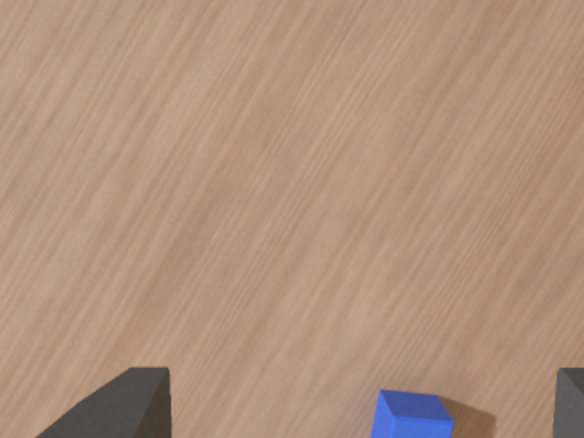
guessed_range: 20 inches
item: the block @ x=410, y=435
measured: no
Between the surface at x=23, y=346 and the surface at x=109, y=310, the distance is 1.6 inches.
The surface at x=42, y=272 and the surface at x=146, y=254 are 1.8 inches apart.
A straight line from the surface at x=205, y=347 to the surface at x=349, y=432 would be 3.2 inches long.
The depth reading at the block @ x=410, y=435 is 12.4 inches.
